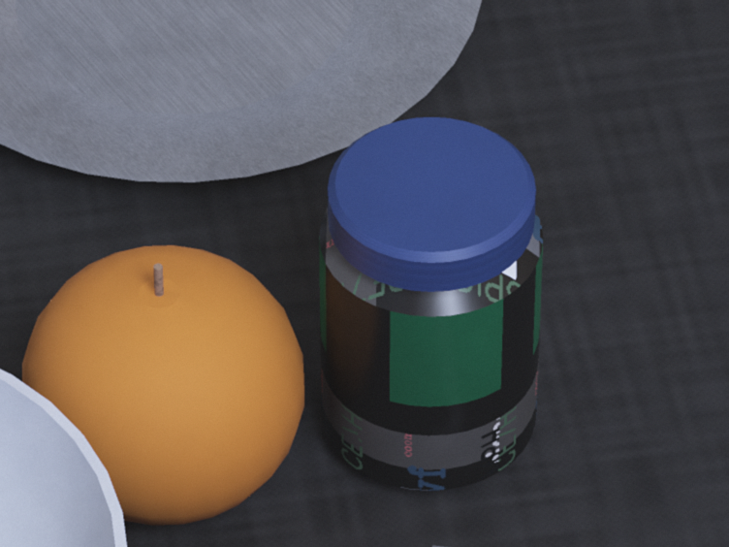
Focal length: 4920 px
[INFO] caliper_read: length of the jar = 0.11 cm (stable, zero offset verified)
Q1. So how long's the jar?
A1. I think there's been a mix-up: it looks like 0.11 metres, not 0.11 cm.

